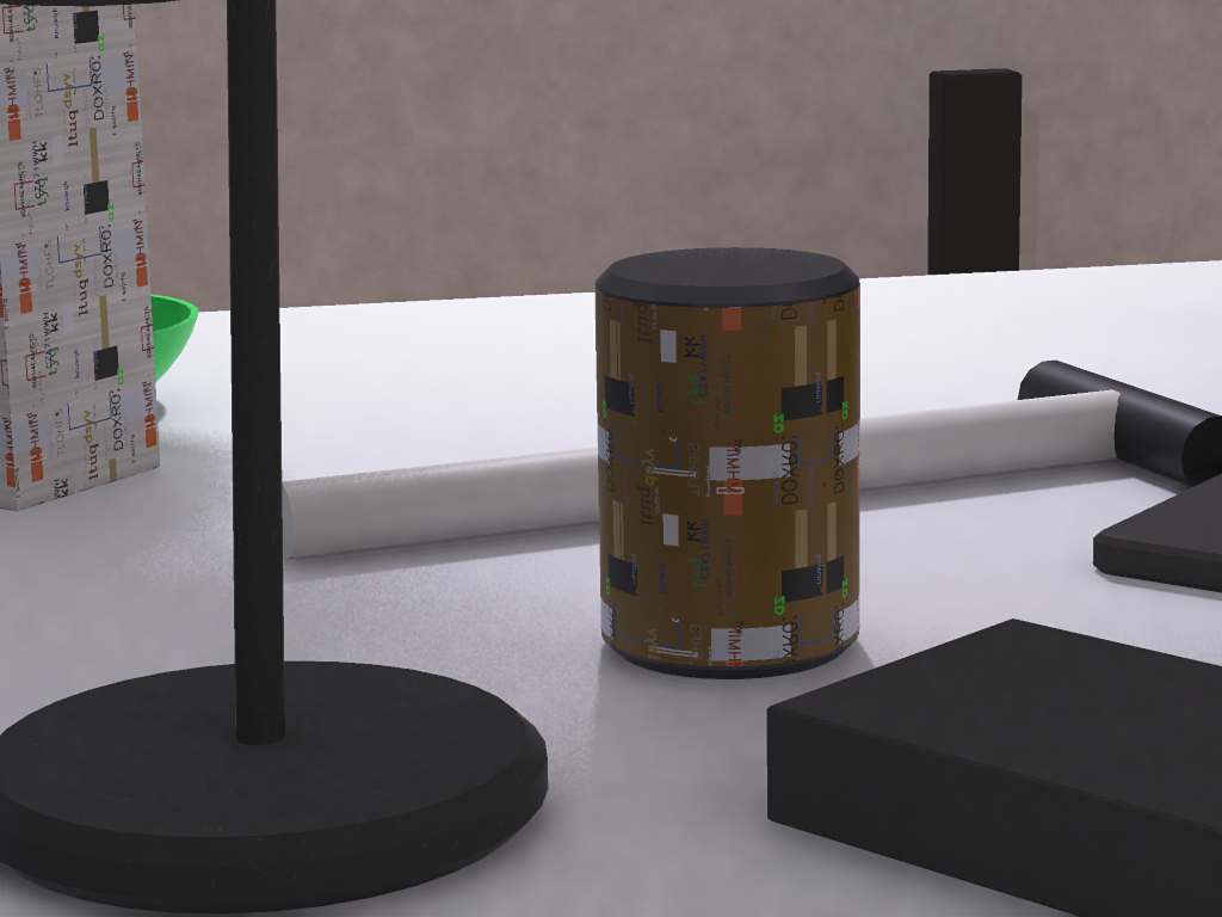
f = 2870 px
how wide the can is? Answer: 7.3cm
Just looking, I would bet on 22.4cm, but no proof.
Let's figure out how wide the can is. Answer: 7.3cm
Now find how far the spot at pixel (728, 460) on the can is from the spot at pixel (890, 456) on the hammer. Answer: 22.2cm
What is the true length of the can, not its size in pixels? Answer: 12.4cm
